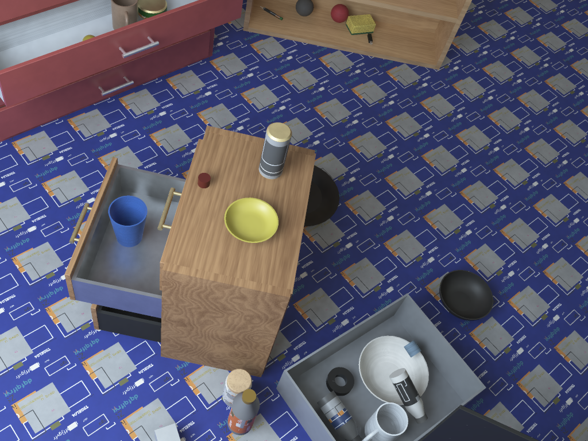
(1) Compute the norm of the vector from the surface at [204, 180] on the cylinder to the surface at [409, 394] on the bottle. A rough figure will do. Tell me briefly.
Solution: Roughly 2 feet in a straight line.
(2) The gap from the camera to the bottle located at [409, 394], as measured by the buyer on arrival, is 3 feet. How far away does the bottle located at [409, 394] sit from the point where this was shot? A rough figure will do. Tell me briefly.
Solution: It's 3 feet, as stated.
